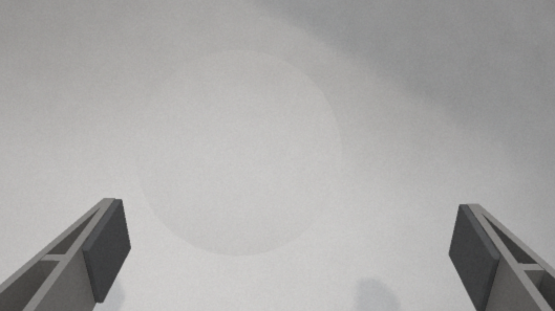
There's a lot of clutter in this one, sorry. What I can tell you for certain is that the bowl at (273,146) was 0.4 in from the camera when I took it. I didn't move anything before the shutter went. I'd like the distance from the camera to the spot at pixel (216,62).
It's about 6.8 in away.

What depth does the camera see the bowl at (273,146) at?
About 6.8 in, going by the photo. Is 0.4 in a typo?

